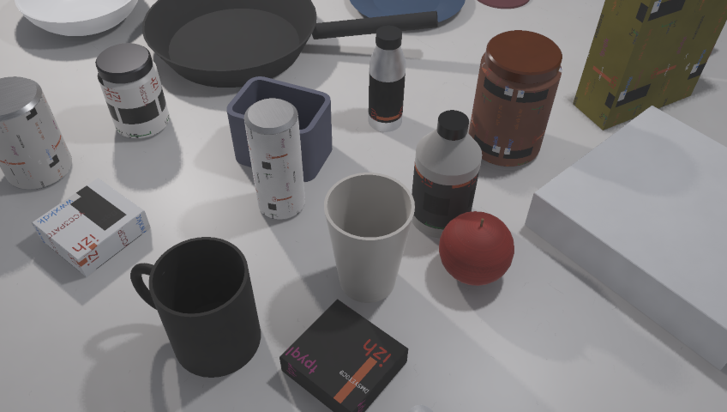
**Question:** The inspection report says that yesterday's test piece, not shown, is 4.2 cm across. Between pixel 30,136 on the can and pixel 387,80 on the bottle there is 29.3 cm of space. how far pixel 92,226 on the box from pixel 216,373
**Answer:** I get 15.9 cm.

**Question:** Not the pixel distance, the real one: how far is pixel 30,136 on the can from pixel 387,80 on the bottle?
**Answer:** I'll go with the given 29.3 cm.

